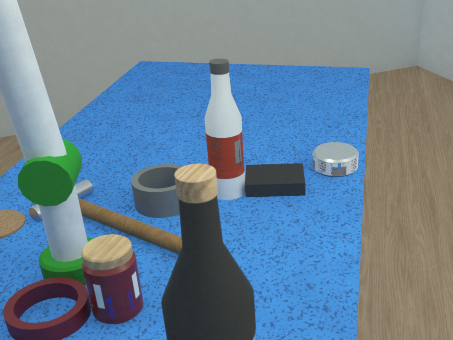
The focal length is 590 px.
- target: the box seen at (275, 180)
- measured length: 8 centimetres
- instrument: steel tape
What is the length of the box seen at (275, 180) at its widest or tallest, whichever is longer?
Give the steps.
Real span = 8.0 cm (as stated)
Answer: 8.0 cm
